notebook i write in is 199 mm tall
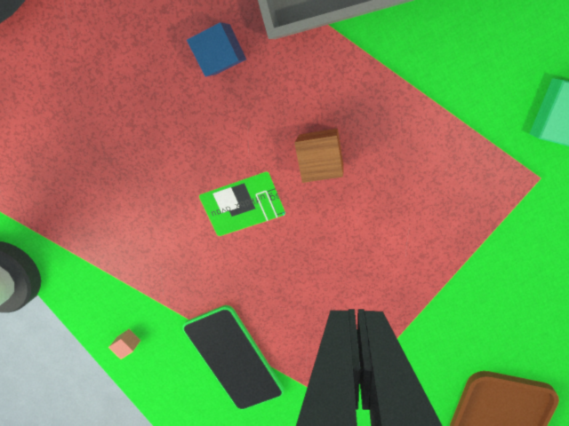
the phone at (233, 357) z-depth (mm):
579
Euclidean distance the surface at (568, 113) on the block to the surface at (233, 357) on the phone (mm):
469
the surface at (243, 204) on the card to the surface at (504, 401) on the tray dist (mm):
419
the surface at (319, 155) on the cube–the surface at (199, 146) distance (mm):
139
